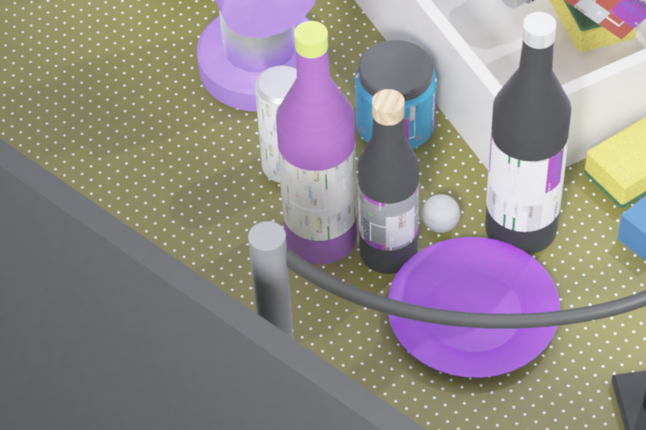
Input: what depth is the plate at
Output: Approx. 1.87 m.
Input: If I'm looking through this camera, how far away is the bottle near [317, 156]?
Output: Approx. 1.76 m.
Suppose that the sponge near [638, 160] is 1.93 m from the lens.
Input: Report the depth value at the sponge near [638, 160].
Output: 1.93 m.
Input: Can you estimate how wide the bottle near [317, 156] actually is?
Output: Approx. 0.07 m.
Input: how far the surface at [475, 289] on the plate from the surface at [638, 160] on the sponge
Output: Approx. 0.23 m.
